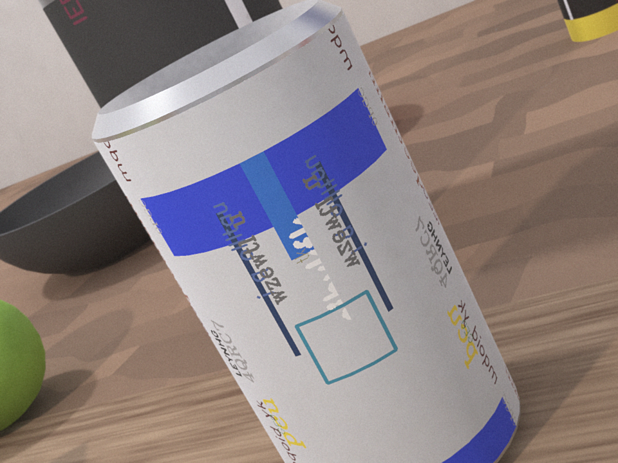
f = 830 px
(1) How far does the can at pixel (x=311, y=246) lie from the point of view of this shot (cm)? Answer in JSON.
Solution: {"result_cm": 17.7}
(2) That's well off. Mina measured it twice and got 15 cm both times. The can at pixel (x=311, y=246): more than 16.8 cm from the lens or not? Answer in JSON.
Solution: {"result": false}
